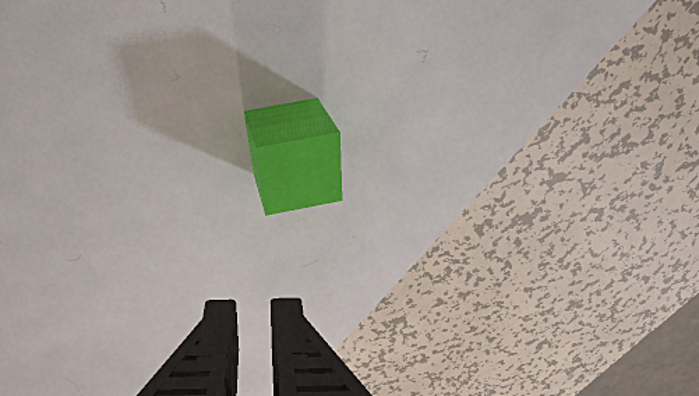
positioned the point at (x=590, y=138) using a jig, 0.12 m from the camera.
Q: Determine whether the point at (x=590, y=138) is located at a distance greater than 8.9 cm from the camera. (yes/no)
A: Yes
